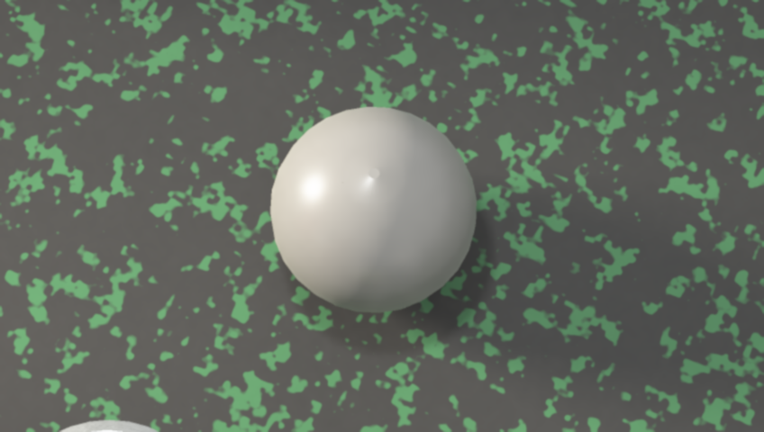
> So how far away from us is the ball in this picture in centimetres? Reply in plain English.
61.8 cm from the camera.
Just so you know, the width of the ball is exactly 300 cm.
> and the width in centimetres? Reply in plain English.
I think there's been a mix-up: it looks like 7 cm, not 300 cm.
